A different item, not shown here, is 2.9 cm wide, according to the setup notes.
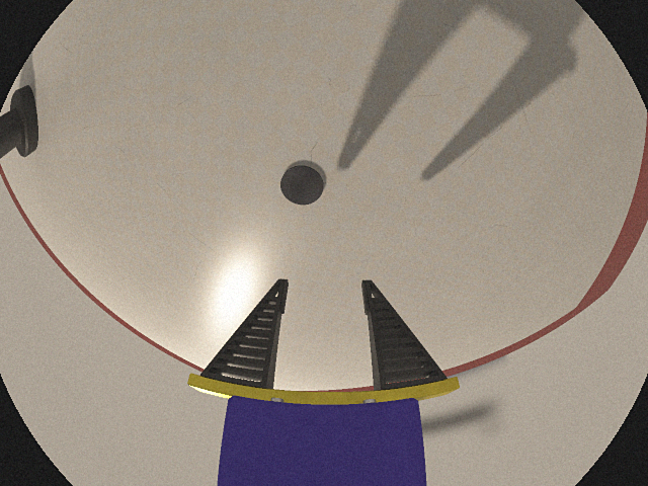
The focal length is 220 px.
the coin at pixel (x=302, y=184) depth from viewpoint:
11.7 cm
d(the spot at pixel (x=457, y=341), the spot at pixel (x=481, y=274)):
17.5 cm
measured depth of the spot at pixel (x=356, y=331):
23.6 cm
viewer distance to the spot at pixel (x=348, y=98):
8.7 cm
